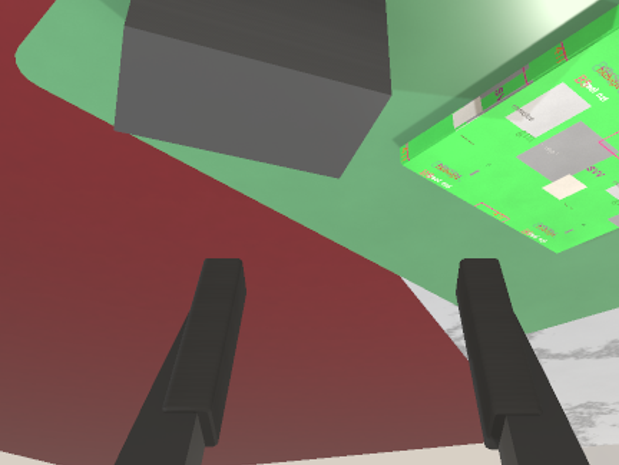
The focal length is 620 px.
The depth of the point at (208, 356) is 5 inches.
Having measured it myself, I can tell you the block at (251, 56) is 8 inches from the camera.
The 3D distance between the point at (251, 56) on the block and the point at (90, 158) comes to 63 inches.
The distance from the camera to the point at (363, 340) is 111 inches.
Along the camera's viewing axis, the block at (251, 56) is 8 inches out.
